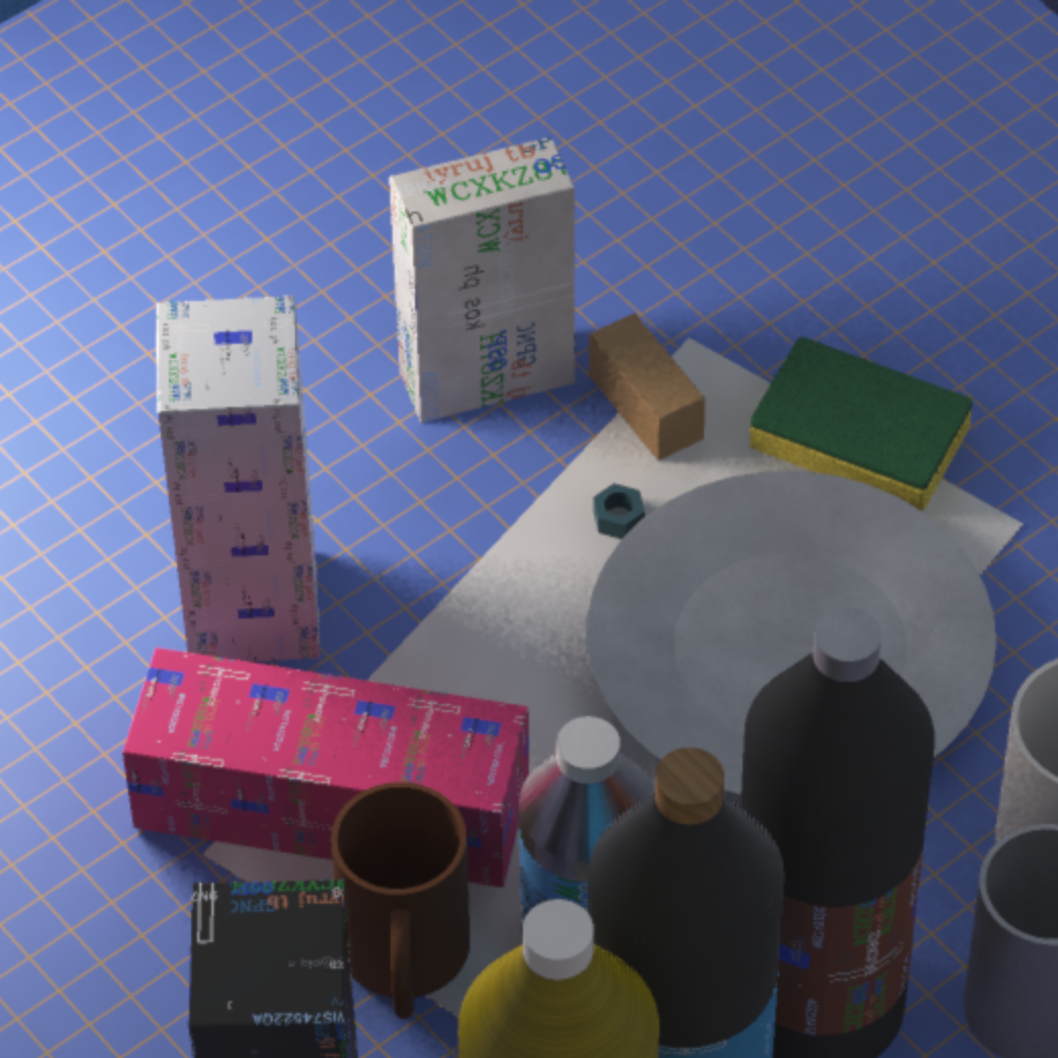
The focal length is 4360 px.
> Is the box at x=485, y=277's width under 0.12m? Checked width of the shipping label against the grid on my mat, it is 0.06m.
yep
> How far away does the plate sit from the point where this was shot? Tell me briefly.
2.33m.
